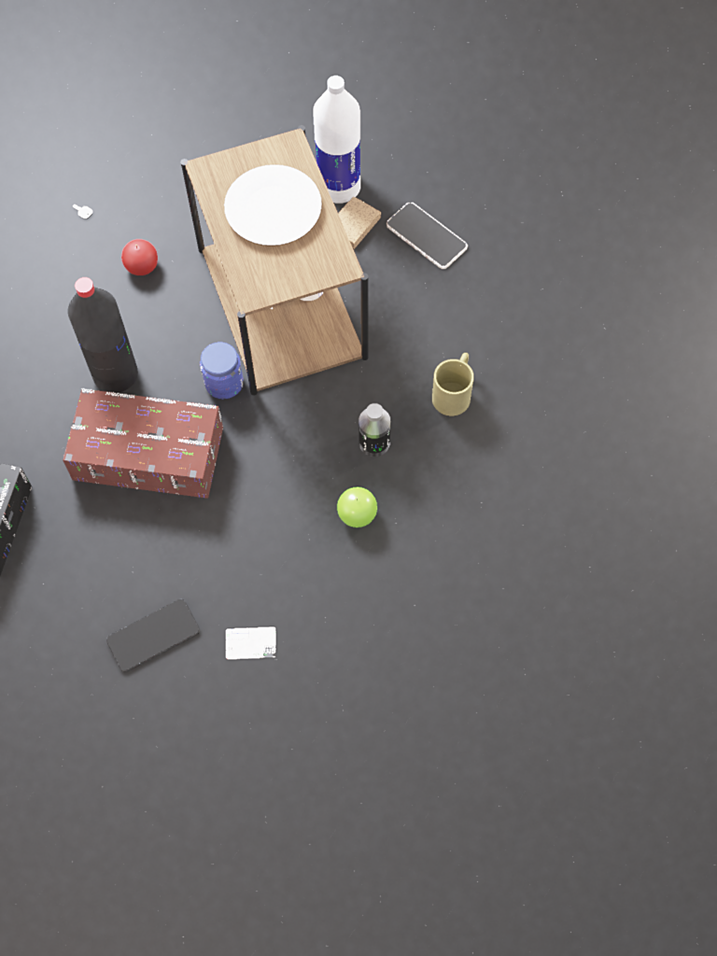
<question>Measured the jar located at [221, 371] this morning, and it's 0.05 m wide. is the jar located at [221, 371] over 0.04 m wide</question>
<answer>yep</answer>
